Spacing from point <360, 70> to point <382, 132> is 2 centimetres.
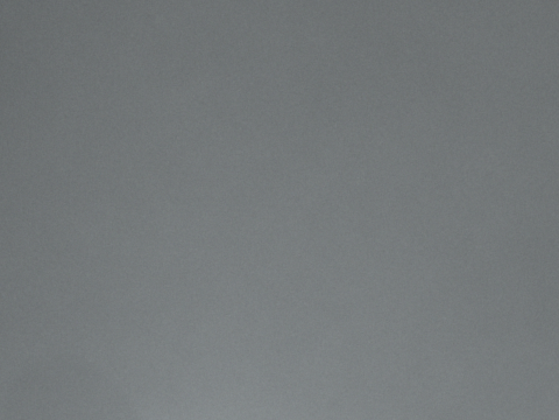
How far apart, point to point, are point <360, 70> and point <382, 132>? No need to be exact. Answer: 2 centimetres.
